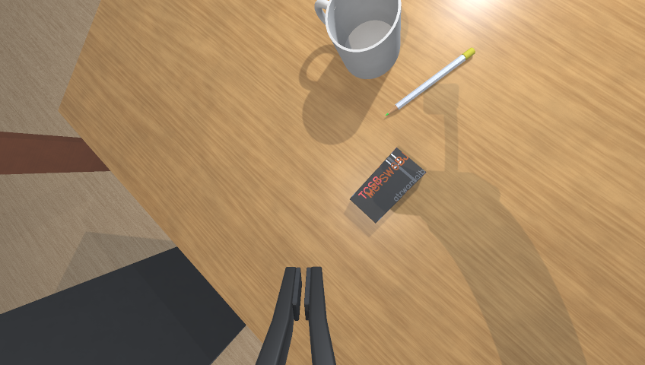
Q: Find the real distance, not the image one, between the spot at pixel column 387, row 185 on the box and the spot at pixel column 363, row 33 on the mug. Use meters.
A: 0.238 m
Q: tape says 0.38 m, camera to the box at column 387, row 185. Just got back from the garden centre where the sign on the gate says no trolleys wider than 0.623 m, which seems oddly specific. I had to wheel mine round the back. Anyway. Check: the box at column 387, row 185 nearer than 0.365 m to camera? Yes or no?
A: no
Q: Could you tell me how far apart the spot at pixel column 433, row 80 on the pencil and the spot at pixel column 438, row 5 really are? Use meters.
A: 0.113 m
